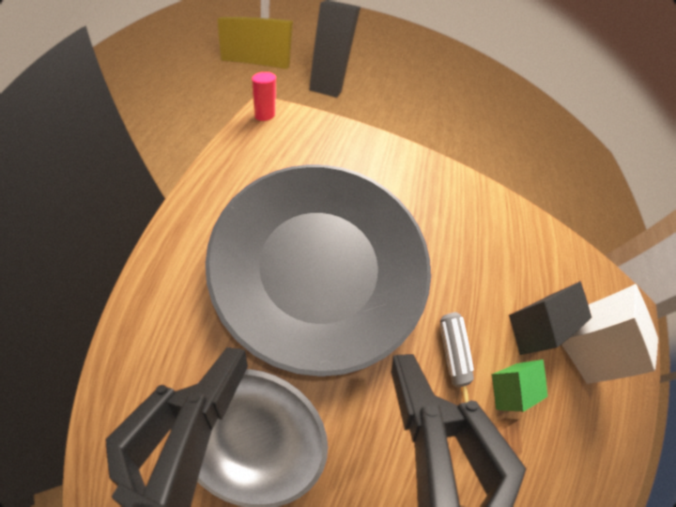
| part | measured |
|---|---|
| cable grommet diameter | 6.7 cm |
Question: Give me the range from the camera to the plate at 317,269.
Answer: 18.4 cm

